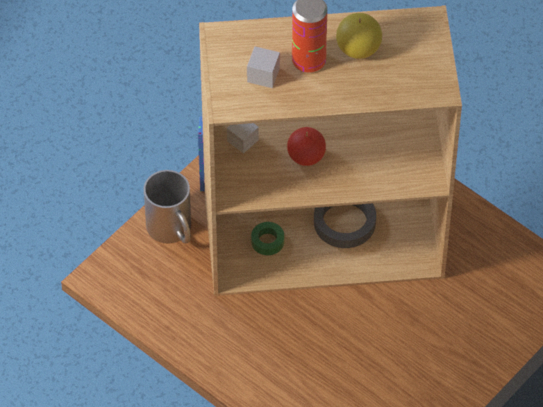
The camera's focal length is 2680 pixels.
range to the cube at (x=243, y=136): 4.3 m
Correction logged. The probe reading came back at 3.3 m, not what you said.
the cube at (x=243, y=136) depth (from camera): 3.3 m
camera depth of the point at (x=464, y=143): 4.3 m
